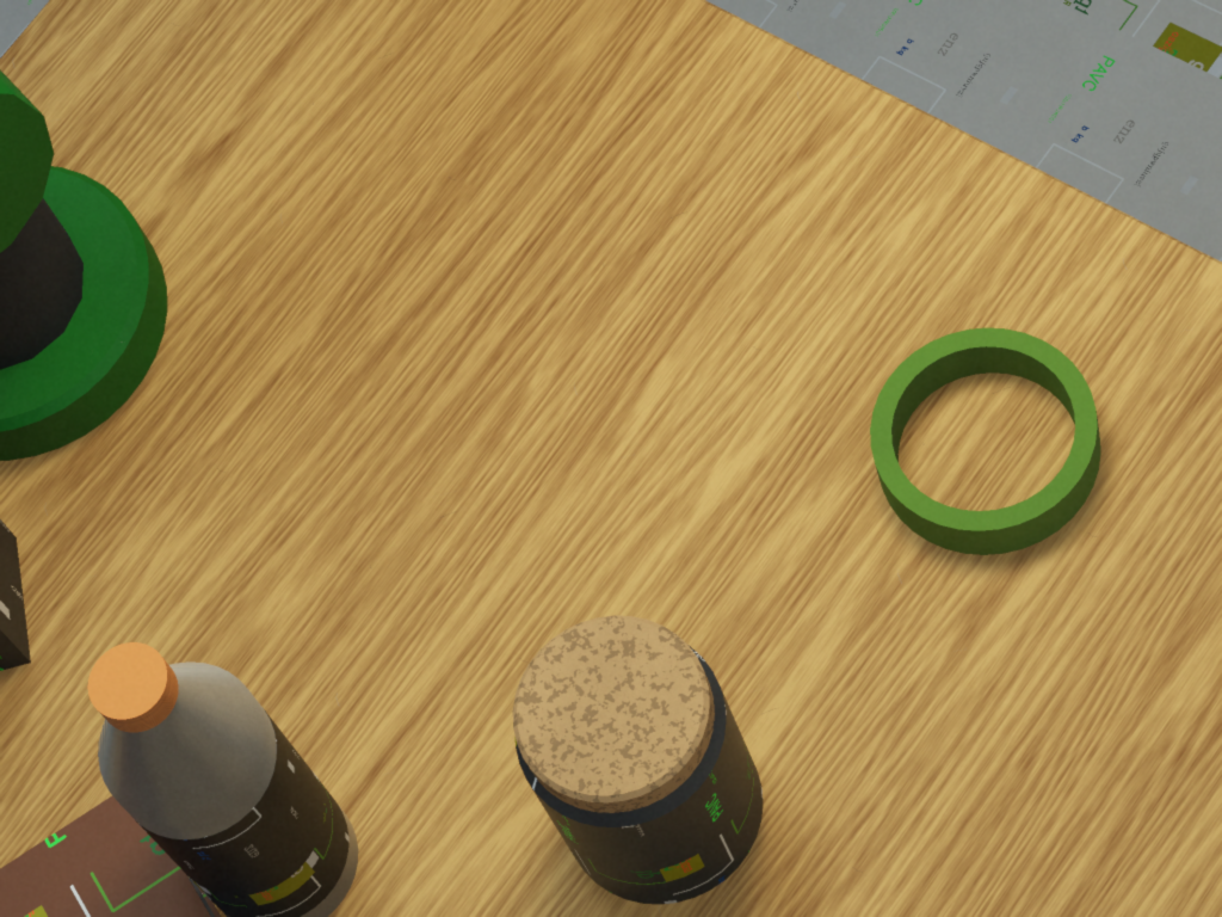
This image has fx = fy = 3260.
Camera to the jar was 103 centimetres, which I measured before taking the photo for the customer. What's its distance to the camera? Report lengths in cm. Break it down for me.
Distance: about 103.0 cm, as given
Answer: 103.0 cm
